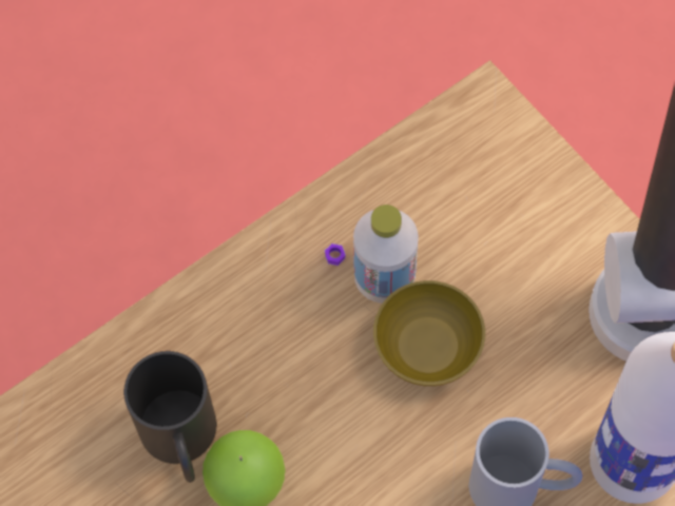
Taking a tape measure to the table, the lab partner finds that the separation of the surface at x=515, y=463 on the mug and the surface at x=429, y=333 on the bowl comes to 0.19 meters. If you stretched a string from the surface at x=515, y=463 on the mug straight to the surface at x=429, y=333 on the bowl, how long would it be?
Straight line: 0.19 meters.
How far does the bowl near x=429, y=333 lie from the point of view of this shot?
1.95 meters.
